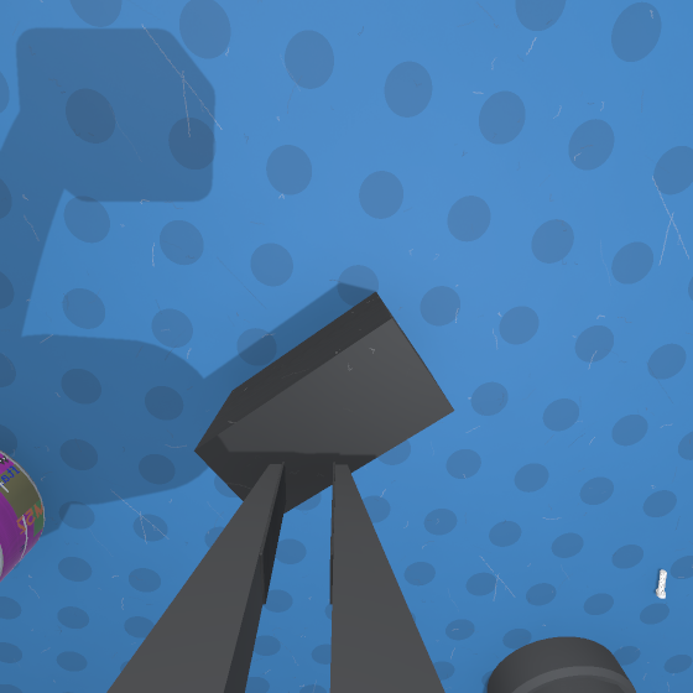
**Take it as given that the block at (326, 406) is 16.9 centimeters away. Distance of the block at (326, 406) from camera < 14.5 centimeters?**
No

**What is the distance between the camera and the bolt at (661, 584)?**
Approx. 29.5 centimeters

